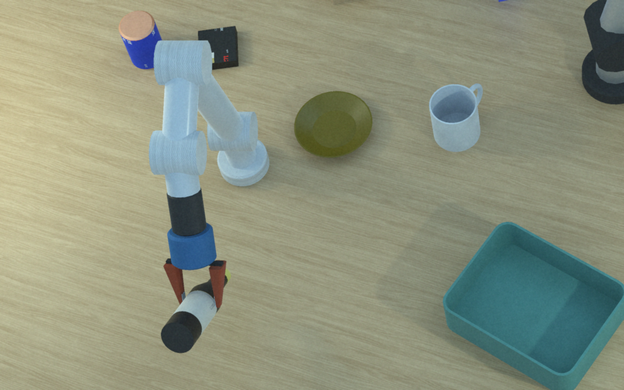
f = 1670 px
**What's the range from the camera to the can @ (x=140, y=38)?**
333 cm

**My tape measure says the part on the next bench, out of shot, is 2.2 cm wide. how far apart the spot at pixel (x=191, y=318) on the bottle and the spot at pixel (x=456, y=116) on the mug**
72 cm

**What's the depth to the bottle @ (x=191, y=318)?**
285 cm

